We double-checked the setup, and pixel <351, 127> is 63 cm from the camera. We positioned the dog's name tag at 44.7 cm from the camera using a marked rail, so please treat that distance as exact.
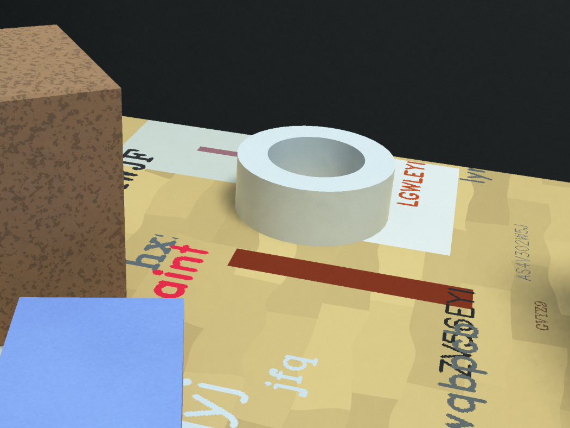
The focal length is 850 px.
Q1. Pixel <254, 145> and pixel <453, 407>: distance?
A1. Straight line: 13.2 cm.

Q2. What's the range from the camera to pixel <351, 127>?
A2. The stated value is 63 cm.

